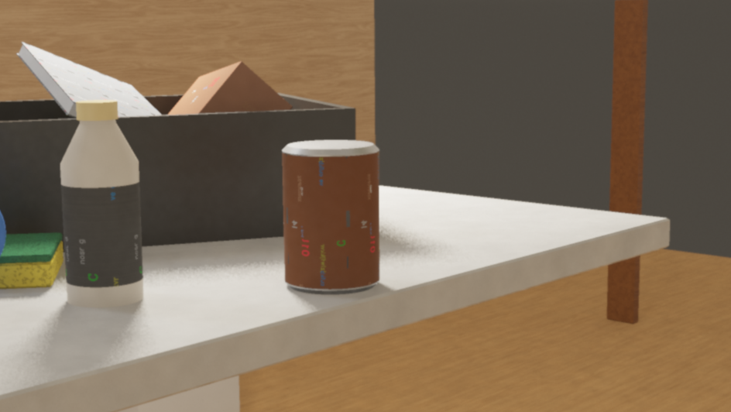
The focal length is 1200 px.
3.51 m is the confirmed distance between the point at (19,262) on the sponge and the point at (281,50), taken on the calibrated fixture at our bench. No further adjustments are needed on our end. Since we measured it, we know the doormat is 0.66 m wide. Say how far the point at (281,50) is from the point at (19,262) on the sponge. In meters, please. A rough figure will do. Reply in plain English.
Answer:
It comes to 3.51 m.
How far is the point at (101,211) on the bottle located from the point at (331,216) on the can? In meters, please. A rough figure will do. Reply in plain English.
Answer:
0.12 m
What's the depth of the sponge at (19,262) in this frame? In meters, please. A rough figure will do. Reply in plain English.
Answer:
0.66 m.
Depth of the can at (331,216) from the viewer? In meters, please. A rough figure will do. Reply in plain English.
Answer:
0.63 m.
